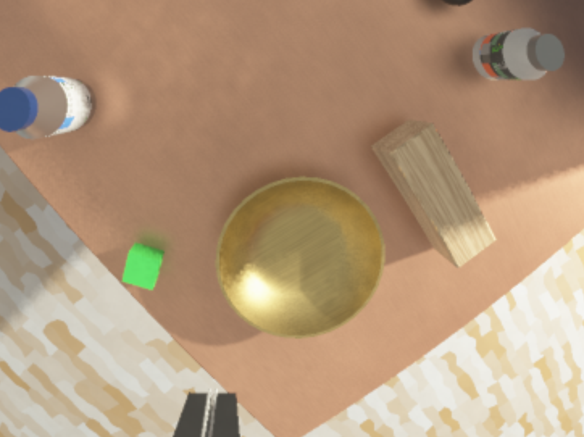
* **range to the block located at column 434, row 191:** 377 mm.
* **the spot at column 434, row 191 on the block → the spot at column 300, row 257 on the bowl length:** 138 mm.
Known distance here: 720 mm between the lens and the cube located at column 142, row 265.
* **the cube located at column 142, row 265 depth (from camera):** 720 mm.
